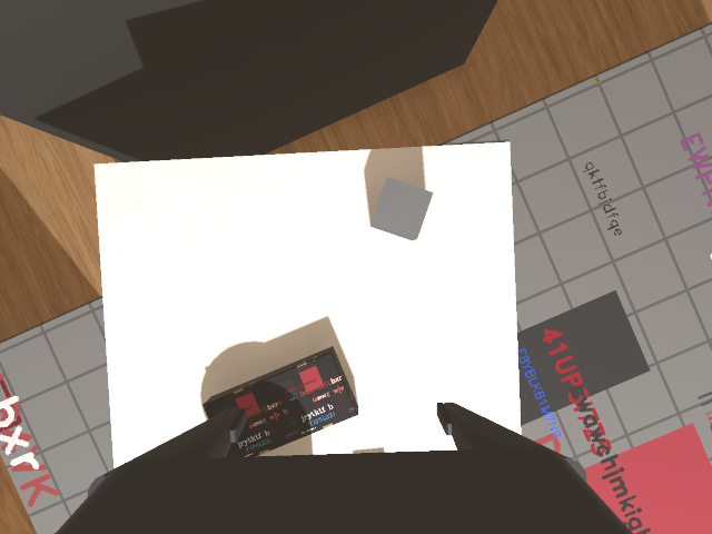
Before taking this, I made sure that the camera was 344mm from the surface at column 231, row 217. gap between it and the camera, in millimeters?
344mm
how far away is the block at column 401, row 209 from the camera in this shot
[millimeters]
307mm
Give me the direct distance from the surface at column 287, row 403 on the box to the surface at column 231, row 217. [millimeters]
147mm
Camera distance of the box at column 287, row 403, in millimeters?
326mm
